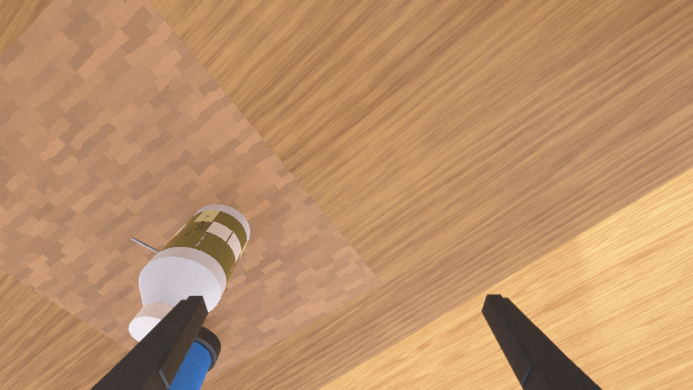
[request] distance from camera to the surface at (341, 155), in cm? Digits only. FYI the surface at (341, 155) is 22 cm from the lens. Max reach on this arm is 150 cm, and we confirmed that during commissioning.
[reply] 22
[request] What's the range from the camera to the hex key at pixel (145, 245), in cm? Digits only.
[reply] 24.1
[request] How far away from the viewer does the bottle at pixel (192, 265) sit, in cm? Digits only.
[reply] 16.5
